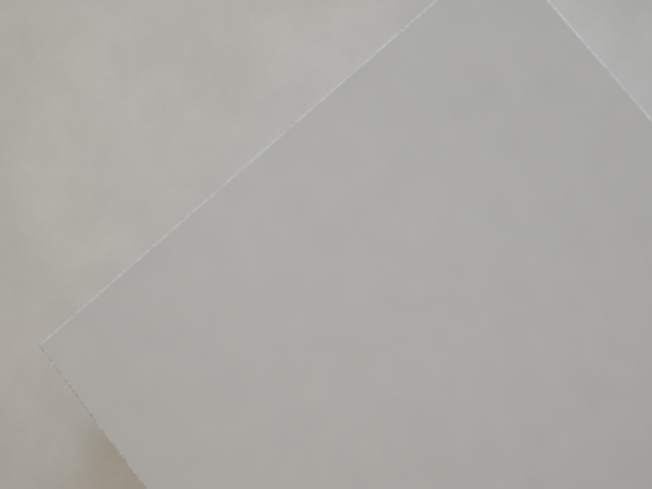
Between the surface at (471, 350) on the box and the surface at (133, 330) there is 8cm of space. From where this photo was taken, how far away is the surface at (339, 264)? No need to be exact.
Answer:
~16cm
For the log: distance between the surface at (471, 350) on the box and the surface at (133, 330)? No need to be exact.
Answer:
8cm
